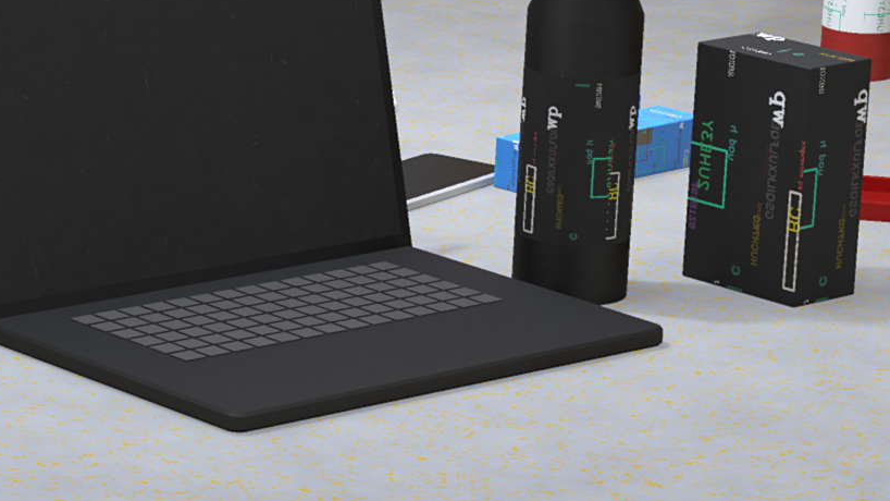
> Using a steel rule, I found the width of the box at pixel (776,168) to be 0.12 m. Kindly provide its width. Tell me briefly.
0.12 m
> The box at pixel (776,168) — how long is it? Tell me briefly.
0.18 m.
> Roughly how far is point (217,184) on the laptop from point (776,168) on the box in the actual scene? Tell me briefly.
I get 0.38 m.
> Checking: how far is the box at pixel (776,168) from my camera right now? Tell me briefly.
The depth is 3 m.
